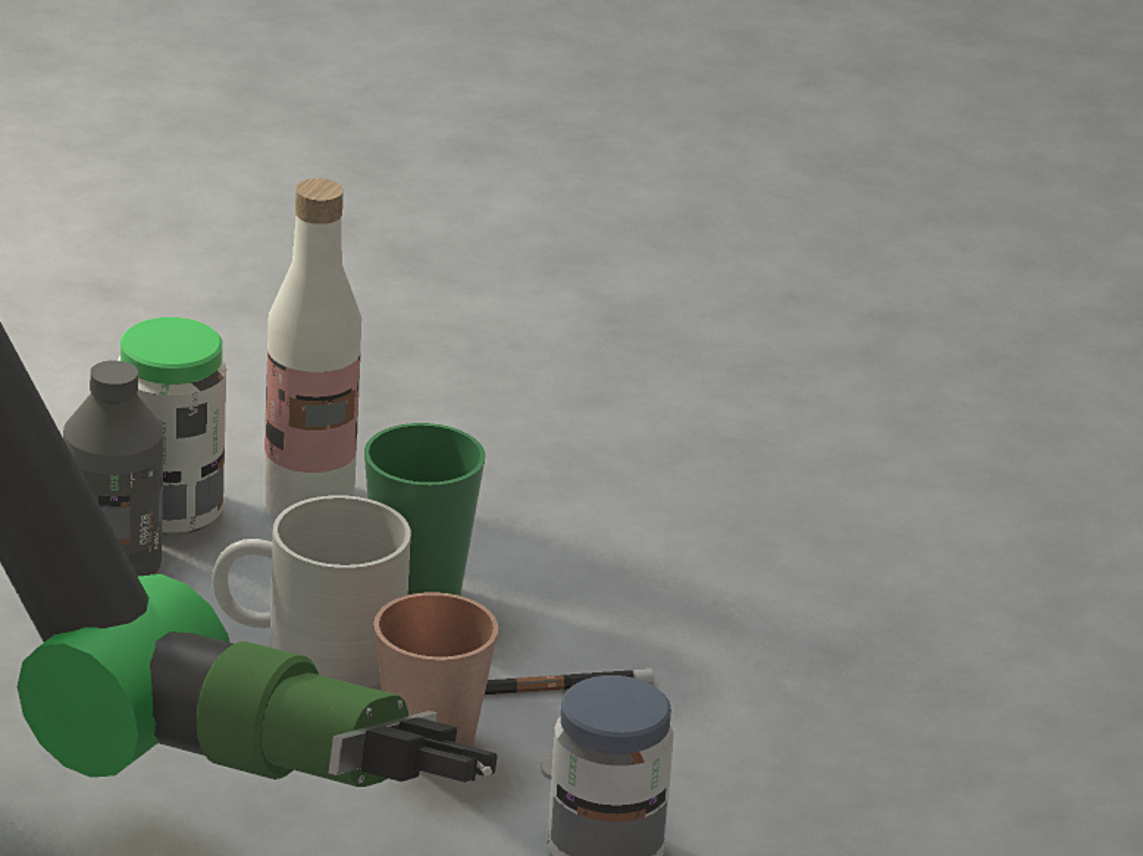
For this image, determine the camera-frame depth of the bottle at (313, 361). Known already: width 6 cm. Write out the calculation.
Physical span ≈ 6.0 cm (given)
Edge pixels: (267, 346), (360, 349)
Span in pixels = √((360 - 267)² + (349 - 346)²) = 93 px
Focal length ≈ 4910 px
Depth = focal length × physical span / span in pixels = 4910 × 6.0 / 93 = 316.8 cm
